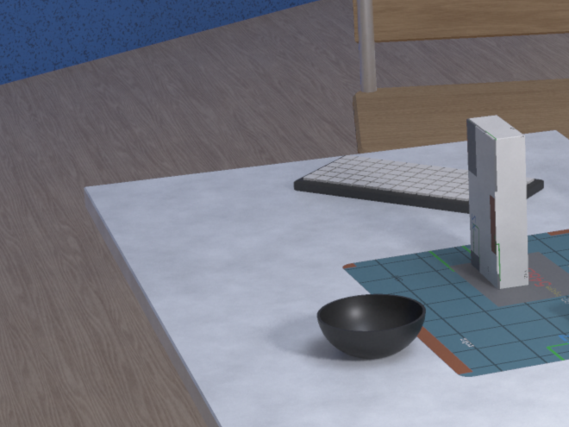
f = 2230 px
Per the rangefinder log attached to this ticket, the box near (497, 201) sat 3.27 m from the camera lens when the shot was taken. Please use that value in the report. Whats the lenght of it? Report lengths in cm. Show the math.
Depth ≈ 327.0 cm (as stated)
Endpoints: (495, 115), (500, 288)
Size in the image = √((500 - 495)² + (288 - 115)²) = 173 px
True size = depth × size in the image / focal length = 327.0 × 173 / 2230 = 25.4 cm
